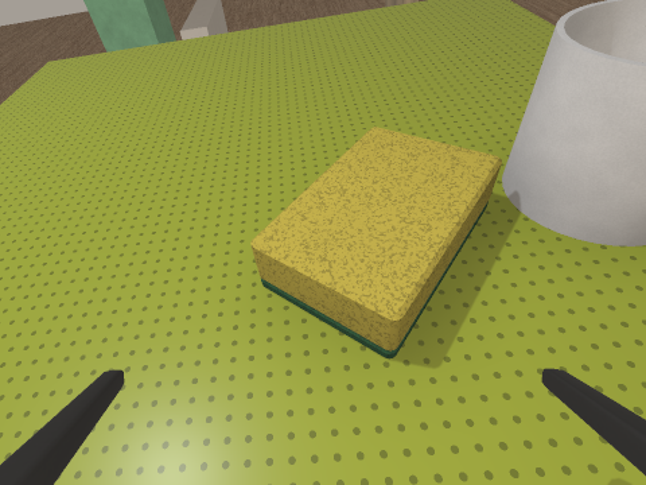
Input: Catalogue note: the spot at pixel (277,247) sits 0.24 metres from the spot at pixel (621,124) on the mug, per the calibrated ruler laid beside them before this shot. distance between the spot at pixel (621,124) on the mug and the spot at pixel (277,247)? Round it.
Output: Going straight from the spot at pixel (621,124) on the mug to the spot at pixel (277,247) covers 0.24 metres.
